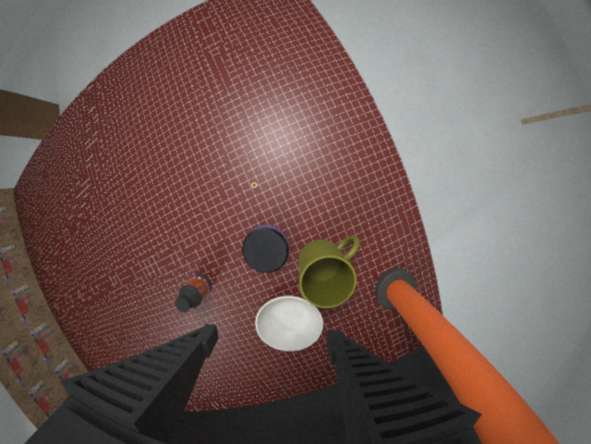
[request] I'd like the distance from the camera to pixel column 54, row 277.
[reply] approx. 45.9cm
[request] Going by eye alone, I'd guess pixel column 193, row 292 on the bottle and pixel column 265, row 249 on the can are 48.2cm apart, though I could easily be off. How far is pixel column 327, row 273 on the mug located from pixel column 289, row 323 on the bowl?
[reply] approx. 13.8cm
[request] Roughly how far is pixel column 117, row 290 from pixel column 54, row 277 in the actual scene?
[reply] approx. 35.5cm
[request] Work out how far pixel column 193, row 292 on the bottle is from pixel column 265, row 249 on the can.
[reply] approx. 15.5cm
